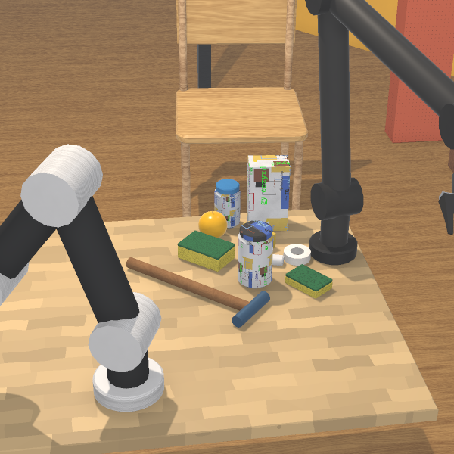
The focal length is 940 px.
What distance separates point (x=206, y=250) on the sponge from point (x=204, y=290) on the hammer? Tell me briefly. About 0.4 ft.
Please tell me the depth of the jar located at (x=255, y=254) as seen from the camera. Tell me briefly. Depth: 6.6 ft.
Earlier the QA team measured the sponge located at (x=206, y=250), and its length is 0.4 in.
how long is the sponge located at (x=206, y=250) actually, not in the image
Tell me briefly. I think there's been a mix-up: it looks like 0.4 ft, not 0.4 in.
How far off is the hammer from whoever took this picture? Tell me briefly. Its depth is about 6.6 ft.
